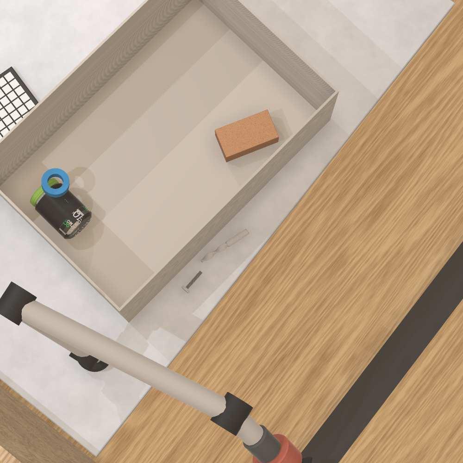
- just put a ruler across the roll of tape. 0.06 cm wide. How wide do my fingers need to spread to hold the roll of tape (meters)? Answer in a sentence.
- That 0.06 cm doesn't fit this picture. I'd estimate 0.06 m.
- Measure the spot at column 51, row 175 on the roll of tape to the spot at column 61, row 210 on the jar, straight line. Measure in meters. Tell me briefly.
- Around 0.08 m.
